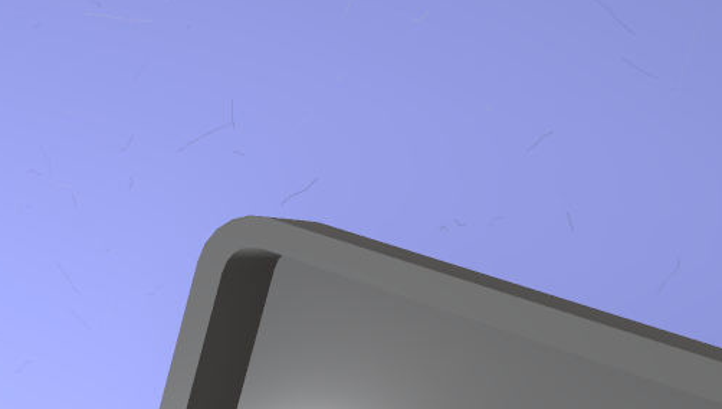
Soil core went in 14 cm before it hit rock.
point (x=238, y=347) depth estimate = 16.3 cm
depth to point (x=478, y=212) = 15.2 cm
